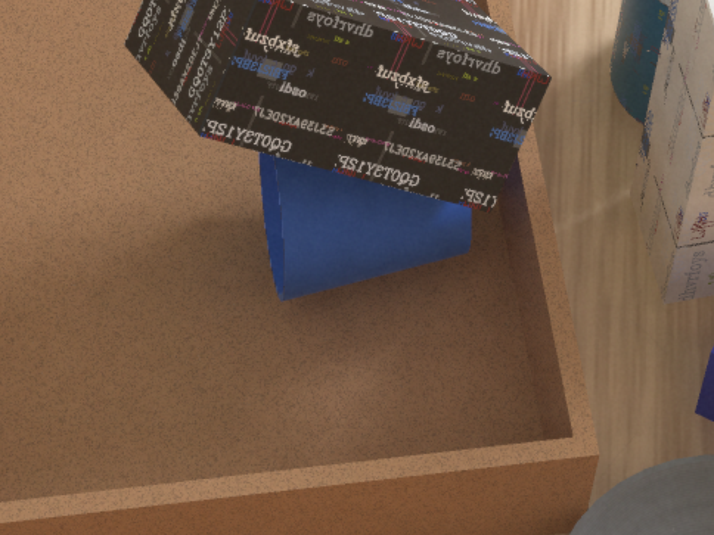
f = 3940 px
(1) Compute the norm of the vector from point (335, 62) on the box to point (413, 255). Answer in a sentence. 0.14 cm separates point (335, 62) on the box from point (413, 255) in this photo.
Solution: I think there's been a mix-up: it looks like 0.14m, not 0.14 cm.
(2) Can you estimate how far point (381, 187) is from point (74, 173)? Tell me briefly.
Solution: Straight line: 0.16m.
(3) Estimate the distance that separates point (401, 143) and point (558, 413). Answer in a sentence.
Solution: My estimate is 0.14m.
